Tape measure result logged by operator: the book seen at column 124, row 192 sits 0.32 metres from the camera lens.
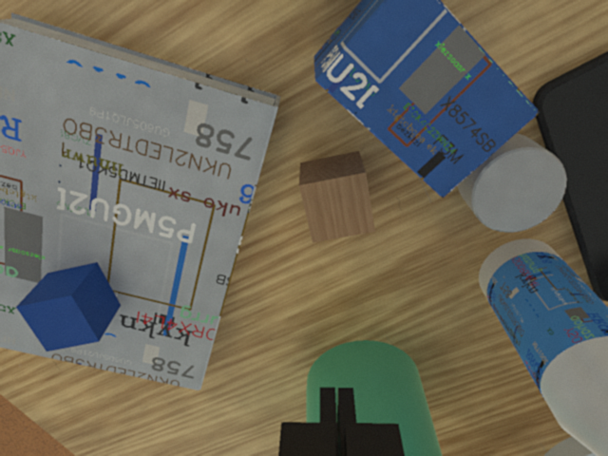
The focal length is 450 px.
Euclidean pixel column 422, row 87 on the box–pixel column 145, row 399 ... 0.418 metres
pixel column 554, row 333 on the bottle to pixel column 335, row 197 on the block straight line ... 0.167 metres
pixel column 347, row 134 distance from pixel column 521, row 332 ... 0.189 metres
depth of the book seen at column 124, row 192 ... 0.32 metres
